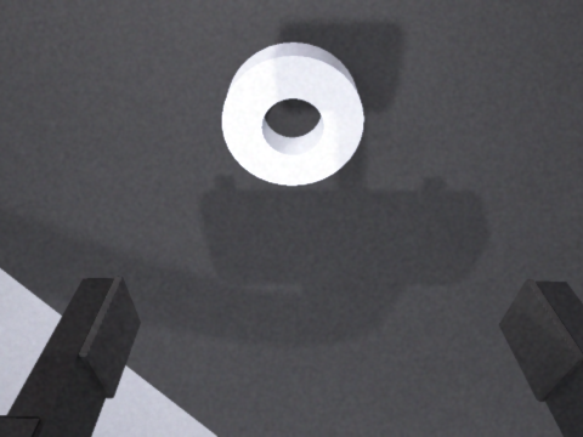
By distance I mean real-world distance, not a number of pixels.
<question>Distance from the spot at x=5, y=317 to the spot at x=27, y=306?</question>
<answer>The distance is about 16.5 centimetres.</answer>
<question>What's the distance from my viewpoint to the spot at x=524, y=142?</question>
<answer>It's 22 centimetres away.</answer>
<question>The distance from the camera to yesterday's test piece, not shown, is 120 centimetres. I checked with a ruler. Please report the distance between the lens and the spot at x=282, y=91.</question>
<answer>The depth is 17.9 centimetres.</answer>
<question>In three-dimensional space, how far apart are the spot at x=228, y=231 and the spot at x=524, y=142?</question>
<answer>I get 19.2 centimetres.</answer>
